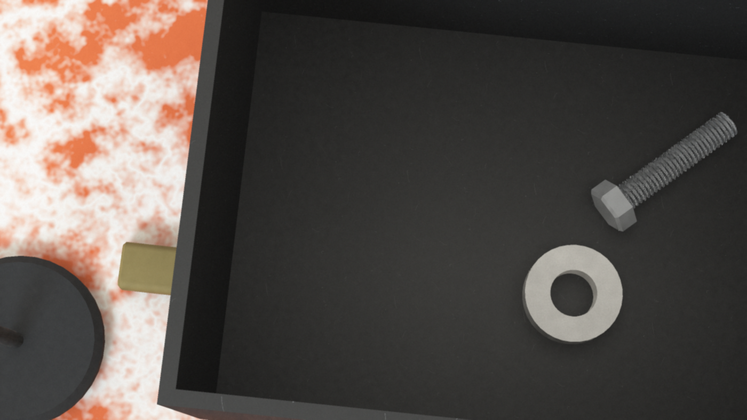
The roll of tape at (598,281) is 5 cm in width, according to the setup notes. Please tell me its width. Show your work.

Physical size ≈ 5.0 cm (as stated)
Answer: 5.0 cm
